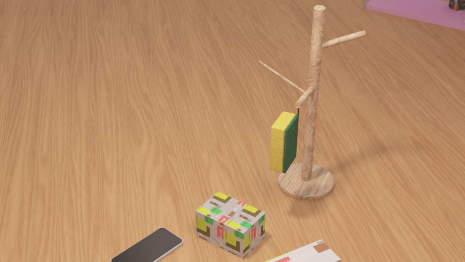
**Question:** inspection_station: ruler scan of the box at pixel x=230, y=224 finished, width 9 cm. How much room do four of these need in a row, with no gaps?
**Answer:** 36 cm

